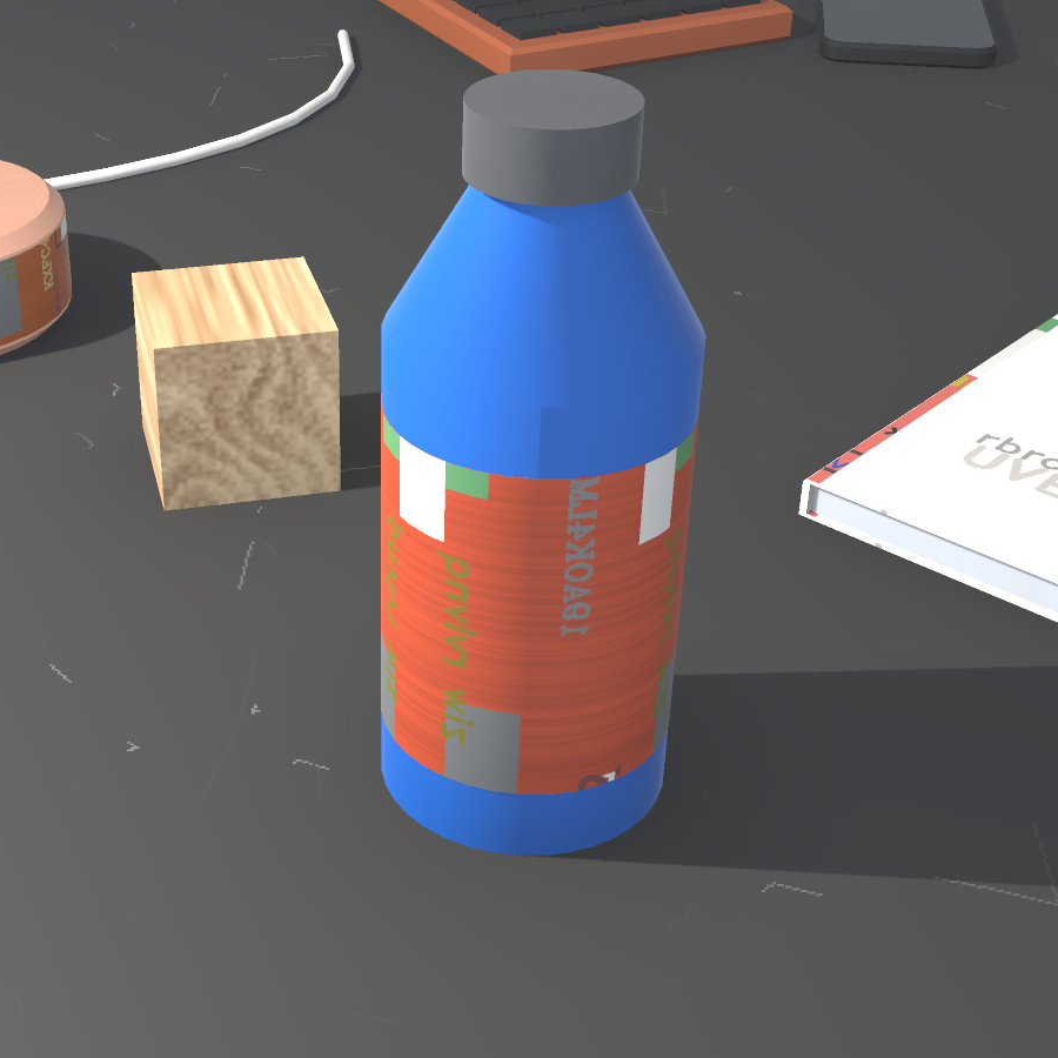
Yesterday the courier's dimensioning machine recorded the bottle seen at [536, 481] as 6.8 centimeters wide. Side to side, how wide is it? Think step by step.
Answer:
Physical size ~ 6.8 cm (given)
There's nothing to calculate: the width is 6.8 cm.
